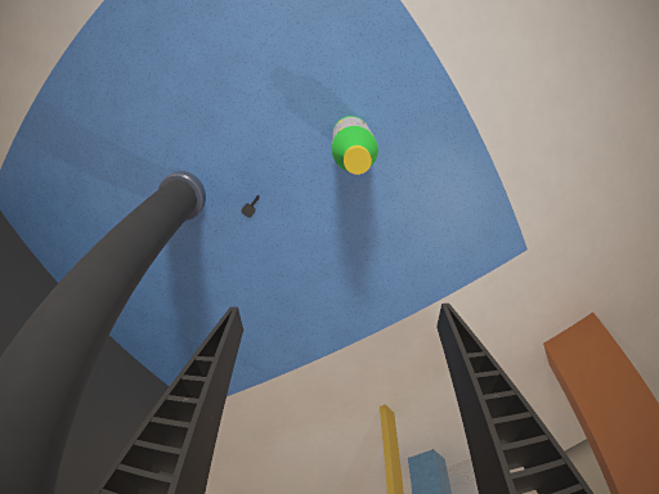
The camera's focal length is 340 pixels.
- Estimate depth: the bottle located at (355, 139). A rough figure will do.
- The bottle located at (355, 139) sits about 38 cm away.
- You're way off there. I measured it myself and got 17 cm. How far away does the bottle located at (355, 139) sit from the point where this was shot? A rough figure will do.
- I'll go with the given 17 cm.
